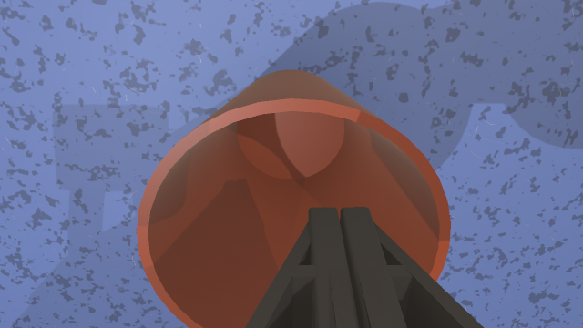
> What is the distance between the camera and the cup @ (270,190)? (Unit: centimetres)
19.6 cm, roughly.
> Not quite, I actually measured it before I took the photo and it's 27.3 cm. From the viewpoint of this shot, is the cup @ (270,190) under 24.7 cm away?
nope
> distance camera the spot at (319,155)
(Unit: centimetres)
It's 28.2 cm away.
